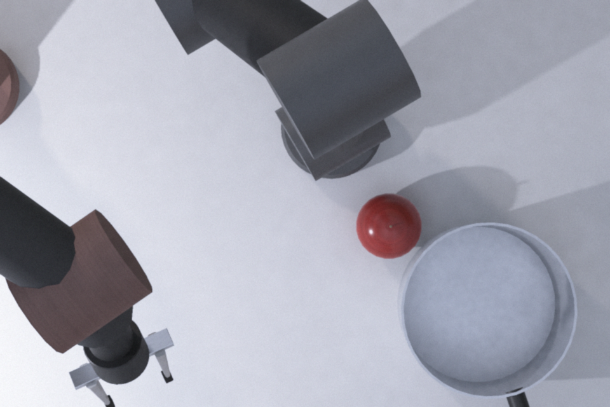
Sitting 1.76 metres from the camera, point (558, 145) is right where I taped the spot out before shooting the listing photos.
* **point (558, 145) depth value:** 1.76 metres
